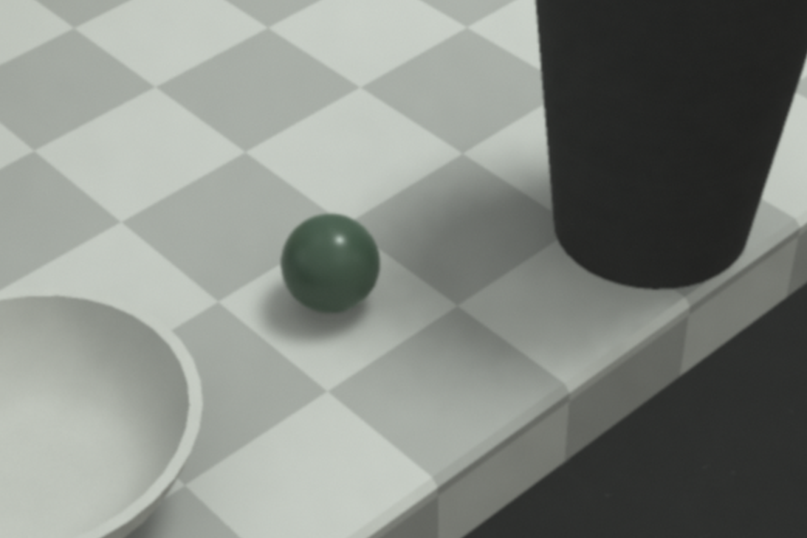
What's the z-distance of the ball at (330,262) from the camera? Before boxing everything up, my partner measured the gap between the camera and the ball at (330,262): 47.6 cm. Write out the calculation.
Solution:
Distance from the camera ≈ 47.6 cm (as stated)
So the depth is 47.6 cm.
